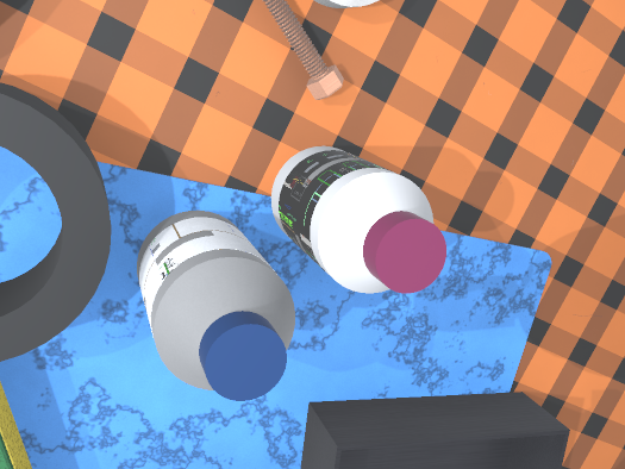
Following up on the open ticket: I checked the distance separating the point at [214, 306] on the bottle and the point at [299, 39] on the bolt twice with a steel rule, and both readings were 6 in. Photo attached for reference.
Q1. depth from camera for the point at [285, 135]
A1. About 15 in.

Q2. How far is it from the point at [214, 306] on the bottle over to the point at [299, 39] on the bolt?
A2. 6 in.

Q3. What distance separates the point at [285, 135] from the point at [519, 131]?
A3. About 6 in.

